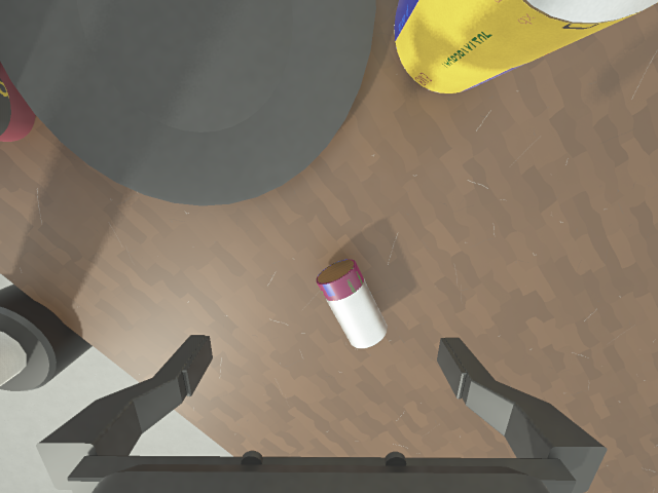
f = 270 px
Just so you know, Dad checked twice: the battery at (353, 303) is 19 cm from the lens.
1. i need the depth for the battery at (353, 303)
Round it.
19 cm.
